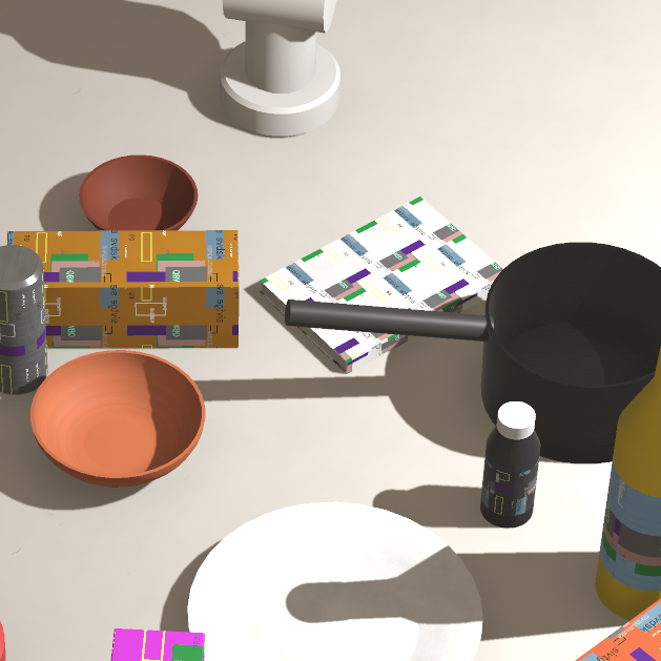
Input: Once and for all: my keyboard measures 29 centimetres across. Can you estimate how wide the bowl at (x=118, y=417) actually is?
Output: The physical width of the bowl at (x=118, y=417) comes out to 14 centimetres.
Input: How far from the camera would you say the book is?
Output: The z-distance from the camera to the book is 293 centimetres.
